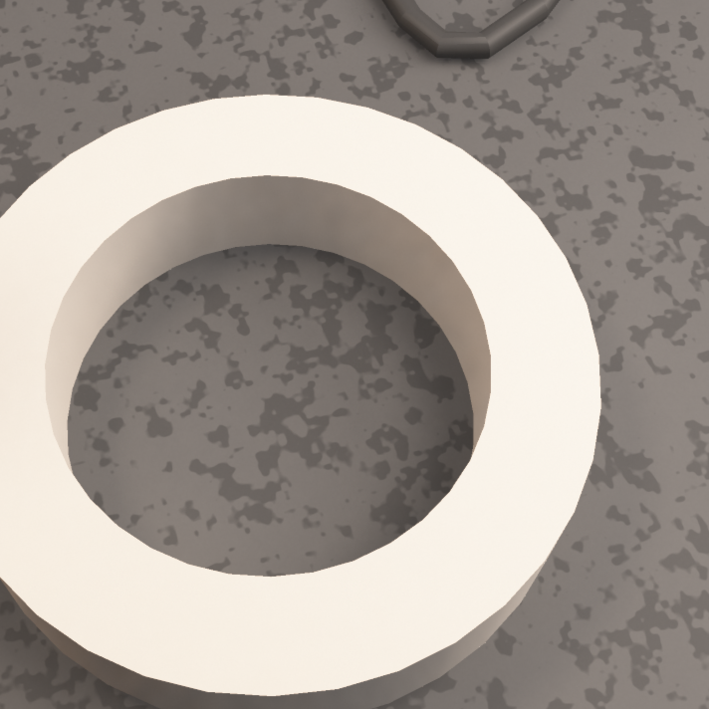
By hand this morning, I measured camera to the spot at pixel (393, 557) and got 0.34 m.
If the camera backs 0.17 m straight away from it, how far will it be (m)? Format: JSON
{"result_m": 0.51}
